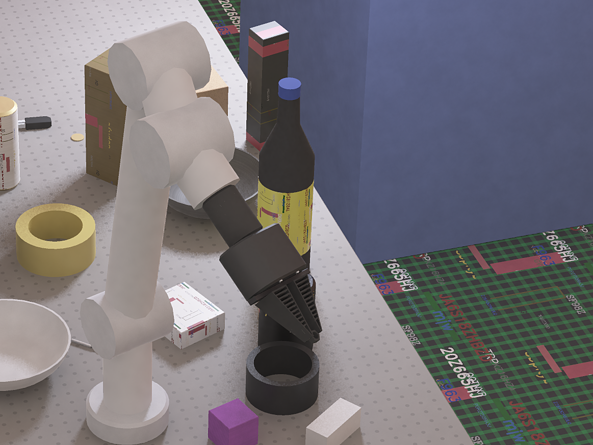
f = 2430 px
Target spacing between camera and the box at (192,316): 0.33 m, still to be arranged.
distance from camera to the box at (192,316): 3.26 m
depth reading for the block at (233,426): 3.05 m
